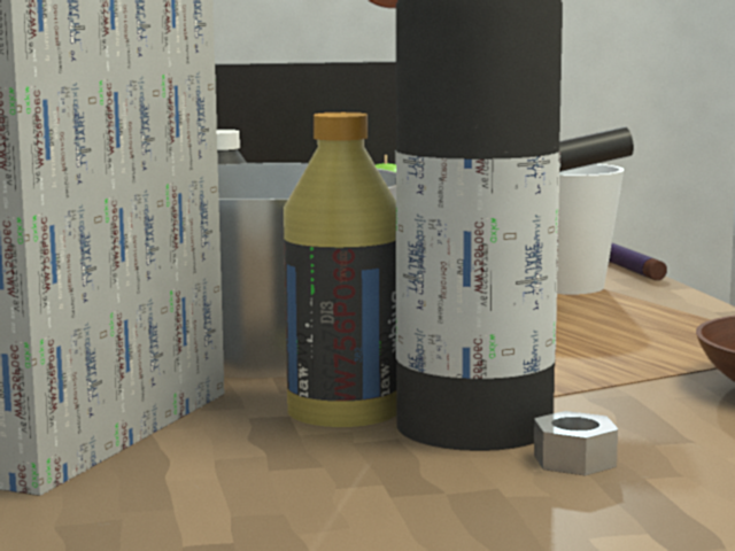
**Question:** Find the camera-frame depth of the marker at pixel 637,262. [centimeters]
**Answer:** 115.5 centimetres.

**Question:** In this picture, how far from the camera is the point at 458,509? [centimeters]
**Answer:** 62.2 centimetres.

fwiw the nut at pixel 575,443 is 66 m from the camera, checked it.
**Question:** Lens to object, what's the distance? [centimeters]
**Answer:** About 66.3 centimetres, going by the photo. Is 66 m a typo?

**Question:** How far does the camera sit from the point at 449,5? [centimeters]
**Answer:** 65.8 centimetres.

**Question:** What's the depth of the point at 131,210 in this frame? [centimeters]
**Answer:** 69.8 centimetres.

